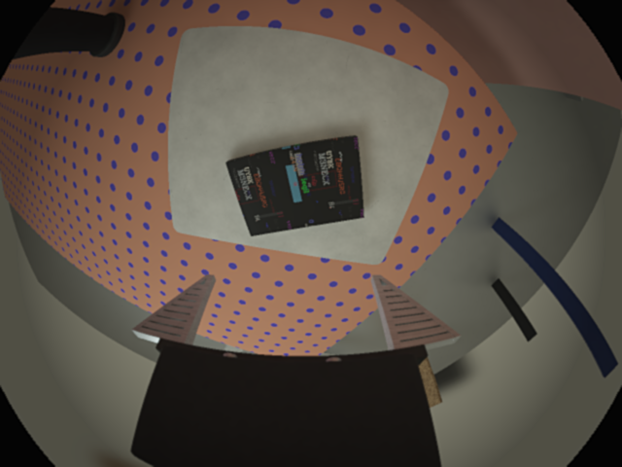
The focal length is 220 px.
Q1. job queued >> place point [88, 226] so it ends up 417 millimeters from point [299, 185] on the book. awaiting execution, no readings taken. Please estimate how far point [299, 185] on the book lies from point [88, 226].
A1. 561 millimeters

